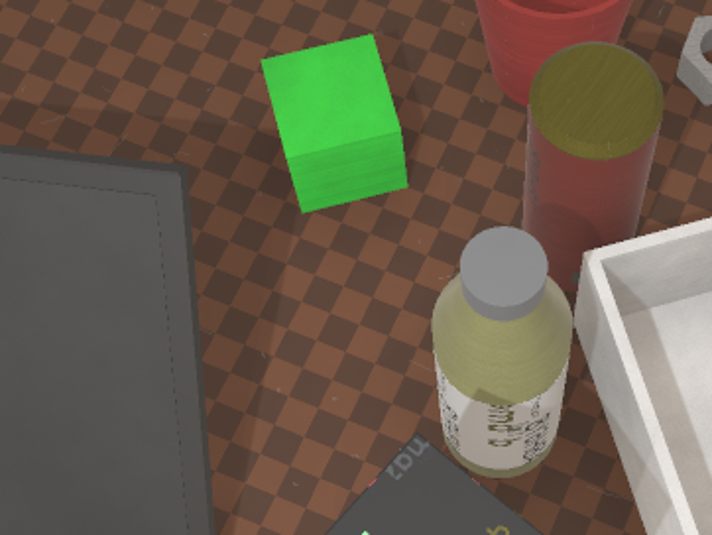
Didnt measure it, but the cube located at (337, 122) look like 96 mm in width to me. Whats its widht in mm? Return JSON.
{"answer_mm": 52}
